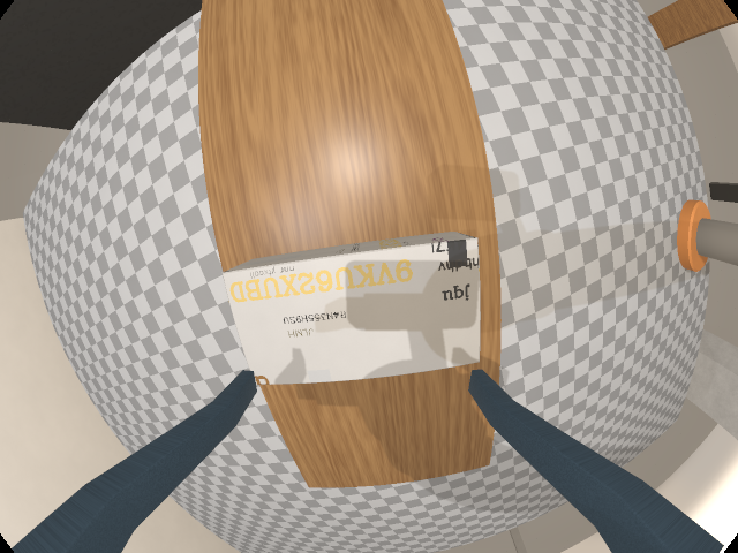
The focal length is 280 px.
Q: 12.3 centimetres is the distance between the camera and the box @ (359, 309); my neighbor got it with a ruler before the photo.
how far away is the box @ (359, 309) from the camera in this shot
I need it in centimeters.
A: Using the given value, 12.3 centimetres.
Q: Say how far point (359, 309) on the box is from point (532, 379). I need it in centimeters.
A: Straight line: 15.3 centimetres.
